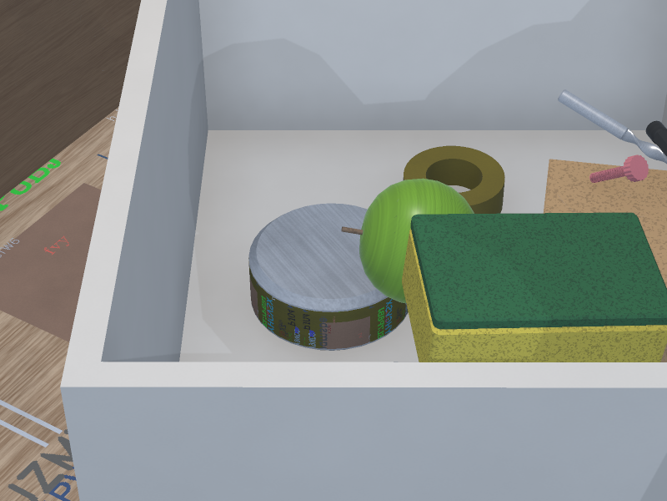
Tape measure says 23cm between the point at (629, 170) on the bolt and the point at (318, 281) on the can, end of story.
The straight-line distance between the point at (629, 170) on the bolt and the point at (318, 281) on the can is 23cm.
